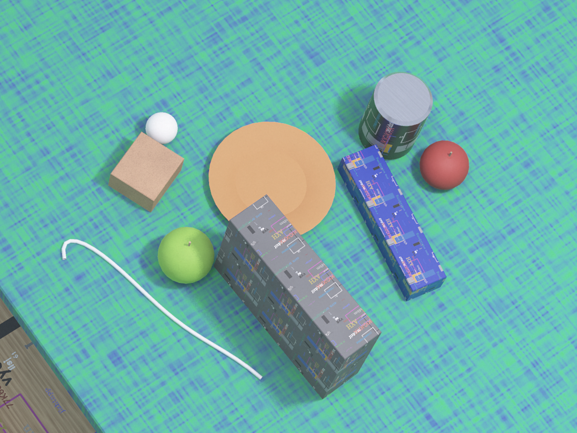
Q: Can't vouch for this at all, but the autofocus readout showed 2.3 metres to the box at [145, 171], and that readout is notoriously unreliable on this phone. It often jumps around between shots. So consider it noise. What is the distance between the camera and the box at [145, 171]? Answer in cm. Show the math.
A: Actual size ≈ 6.7 cm
Endpoints: (123, 156), (168, 187)
Size in pixels = √((168 - 123)² + (187 - 156)²) = 55 px
Focal length ≈ 2120 px
Depth = focal length · actual size / size in pixels = 2120 · 6.7 / 55 = 258.3 cm
